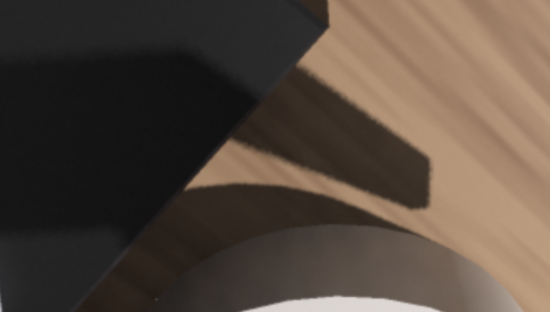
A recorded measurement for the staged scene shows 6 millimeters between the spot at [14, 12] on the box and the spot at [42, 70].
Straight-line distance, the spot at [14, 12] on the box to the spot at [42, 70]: 6 millimeters.
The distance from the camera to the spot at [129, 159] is 79 millimeters.
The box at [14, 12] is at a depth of 73 millimeters.
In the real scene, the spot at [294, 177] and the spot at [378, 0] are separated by 30 millimeters, point to point.
